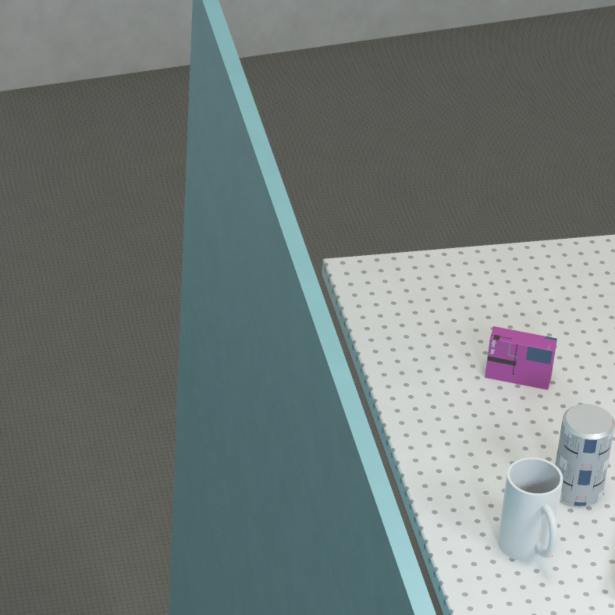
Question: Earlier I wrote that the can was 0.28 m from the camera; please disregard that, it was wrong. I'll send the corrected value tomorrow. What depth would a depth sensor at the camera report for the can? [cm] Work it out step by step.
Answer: Actual span ~ 13.4 cm
Endpoints: (574, 506), (591, 404)
Span in pixels = sqrt((591 - 574)**2 + (506 - 404)**2) = 103 px
Focal length ~ 2600 px
Distance = focal length * actual span / span in pixels = 2600 * 13.4 / 103 = 338.3 cm
